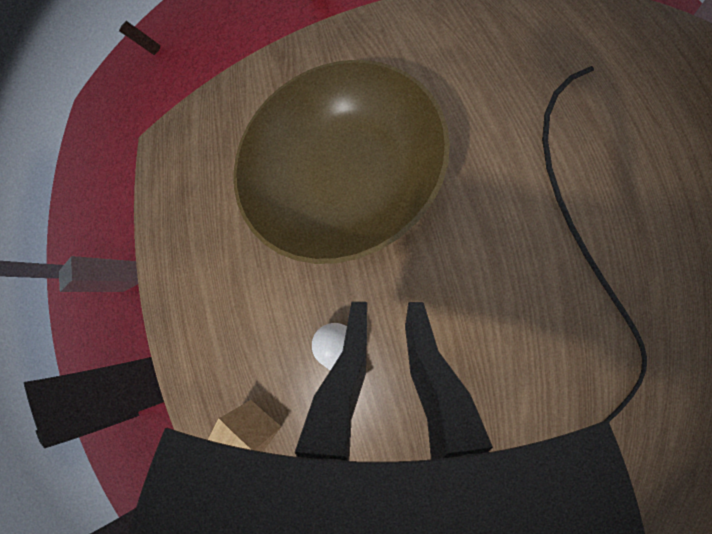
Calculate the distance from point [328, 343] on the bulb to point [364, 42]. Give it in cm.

26.5

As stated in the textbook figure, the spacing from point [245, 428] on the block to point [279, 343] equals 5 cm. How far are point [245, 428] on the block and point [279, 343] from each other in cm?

5

